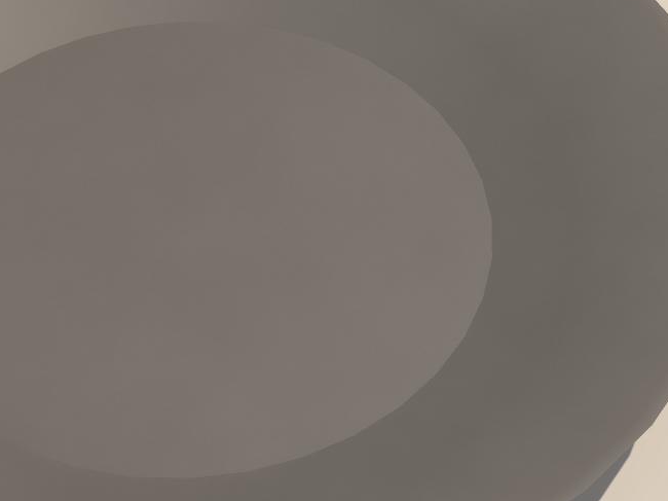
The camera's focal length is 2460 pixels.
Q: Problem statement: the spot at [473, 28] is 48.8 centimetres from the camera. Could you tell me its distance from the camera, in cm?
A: 48.8 centimetres.
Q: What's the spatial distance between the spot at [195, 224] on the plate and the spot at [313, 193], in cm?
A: Approximately 2.3 centimetres.
